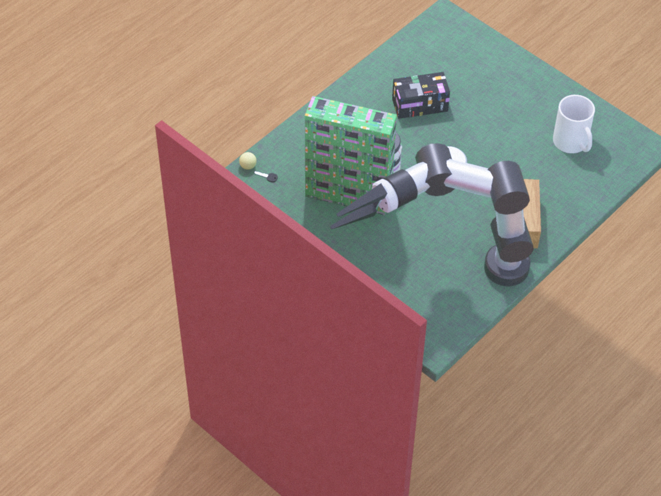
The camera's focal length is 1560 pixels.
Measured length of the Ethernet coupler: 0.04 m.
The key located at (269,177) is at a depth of 3.62 m.
